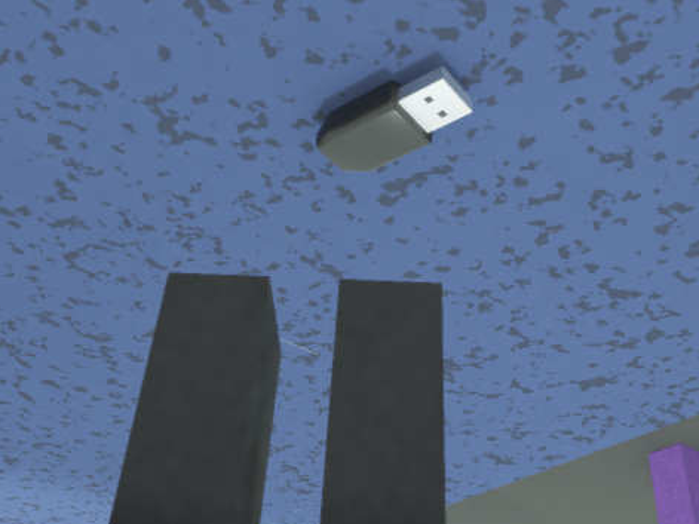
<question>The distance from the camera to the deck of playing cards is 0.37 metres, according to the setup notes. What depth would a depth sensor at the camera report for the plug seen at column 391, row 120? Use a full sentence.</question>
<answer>Measured from the camera, the plug seen at column 391, row 120 is 0.184 metres away.</answer>
